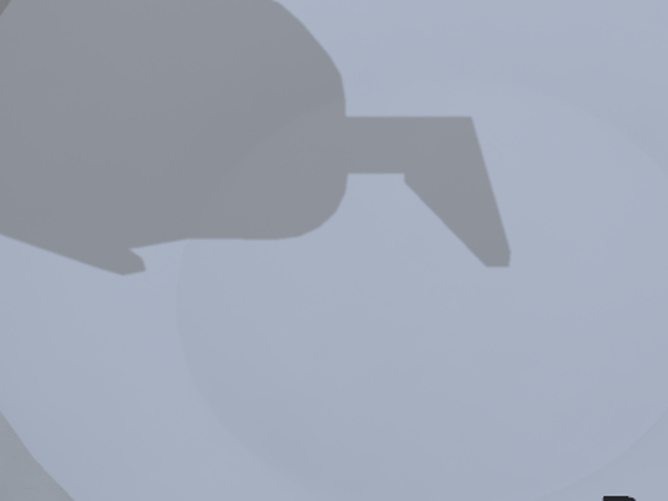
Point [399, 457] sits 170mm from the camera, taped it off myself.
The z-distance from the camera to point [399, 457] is 170mm.
